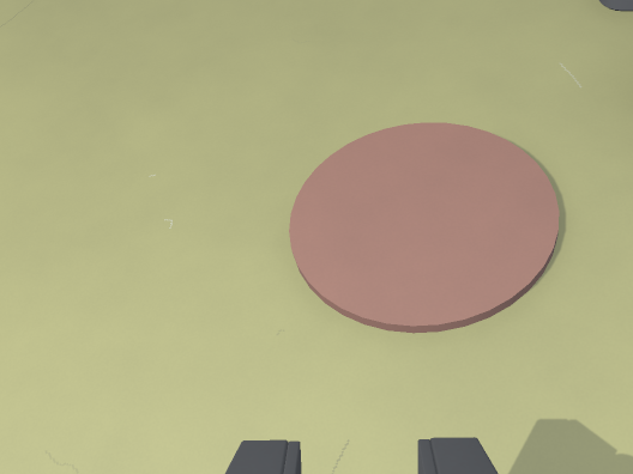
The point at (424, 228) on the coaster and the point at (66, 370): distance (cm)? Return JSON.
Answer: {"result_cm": 12.6}
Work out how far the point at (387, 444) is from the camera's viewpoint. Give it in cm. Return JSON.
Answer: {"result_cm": 20}
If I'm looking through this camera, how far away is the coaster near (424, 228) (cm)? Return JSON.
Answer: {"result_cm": 24.1}
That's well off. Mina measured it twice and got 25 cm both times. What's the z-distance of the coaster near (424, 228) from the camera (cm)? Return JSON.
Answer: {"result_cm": 25}
